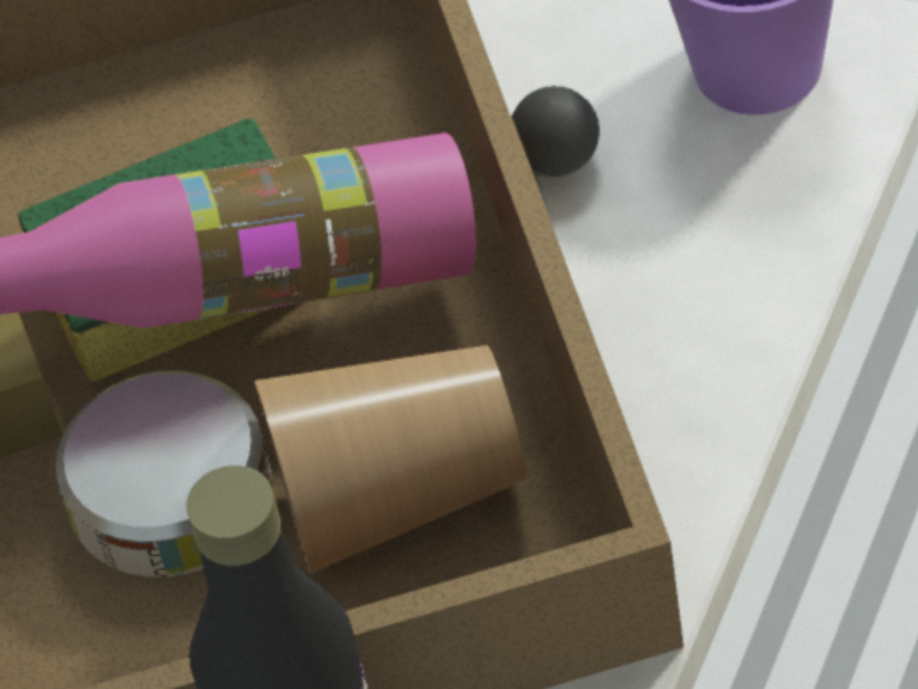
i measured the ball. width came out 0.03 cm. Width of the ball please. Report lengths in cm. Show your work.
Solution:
0.03 cm can't be right, so I'll go by the picture.
Depth ≈ 165.3 cm
Endpoints: (523, 142), (596, 115)
Apparent span = sqrt((596 - 523)^2 + (142 - 115)^2) = 78 px
Focal length ≈ 3830 px
Actual span = depth * apparent span / focal length = 165.3 * 78 / 3830 = 3.4 cm
